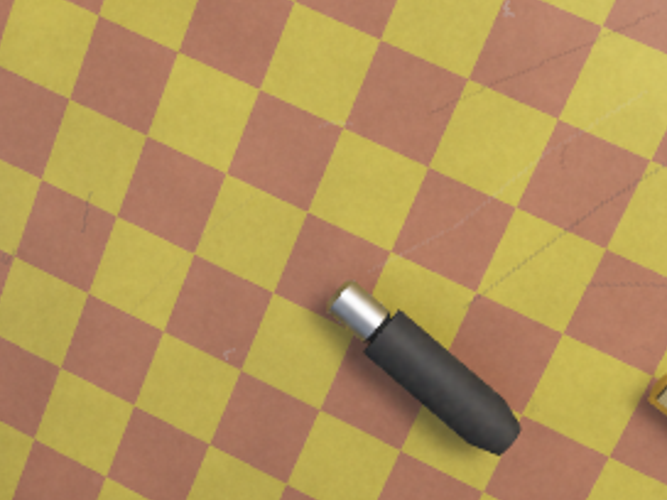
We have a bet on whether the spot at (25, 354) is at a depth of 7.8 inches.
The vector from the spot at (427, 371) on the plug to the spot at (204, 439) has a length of 2.6 inches.
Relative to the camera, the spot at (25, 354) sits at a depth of 9.7 inches.
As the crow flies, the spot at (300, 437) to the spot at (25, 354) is 3 inches.
